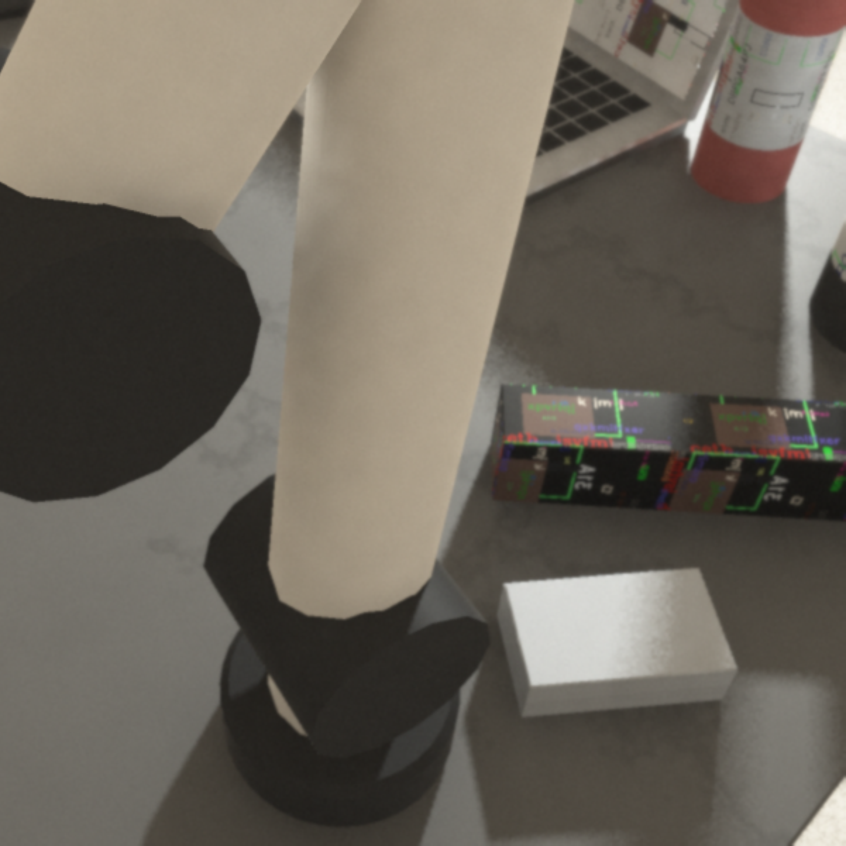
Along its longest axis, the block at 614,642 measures 92 millimetres.
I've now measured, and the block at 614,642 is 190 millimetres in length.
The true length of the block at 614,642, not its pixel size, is 190 millimetres.
